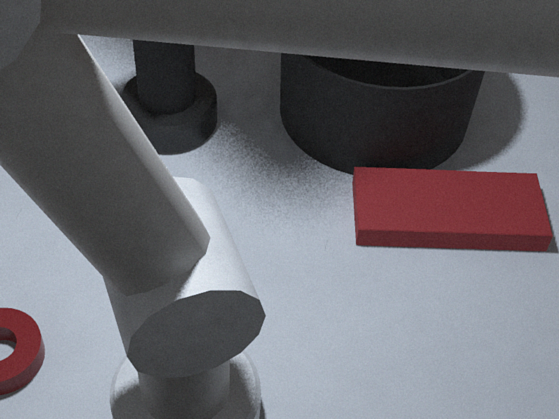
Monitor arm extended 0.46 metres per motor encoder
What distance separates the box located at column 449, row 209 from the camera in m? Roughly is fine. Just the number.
0.79
